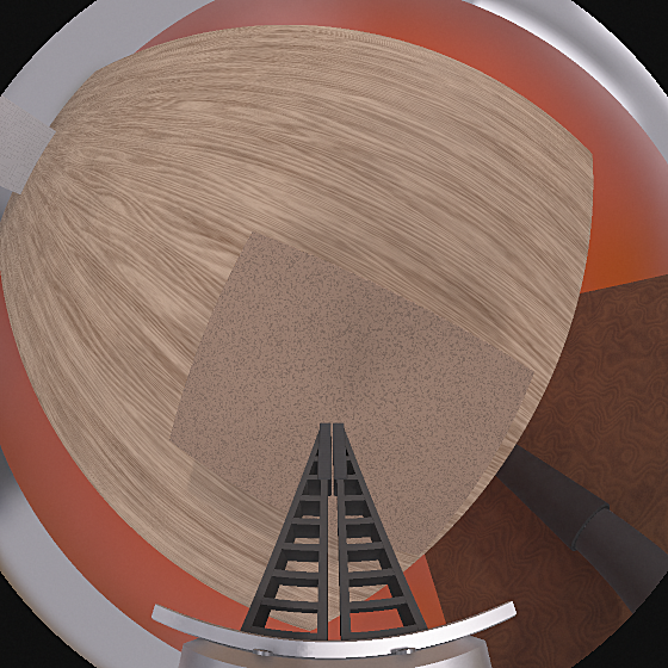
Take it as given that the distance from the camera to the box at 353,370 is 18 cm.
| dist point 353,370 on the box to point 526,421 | 24 cm |
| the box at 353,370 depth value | 18 cm |
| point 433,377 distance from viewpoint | 18 cm |
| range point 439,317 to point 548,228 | 25 cm |
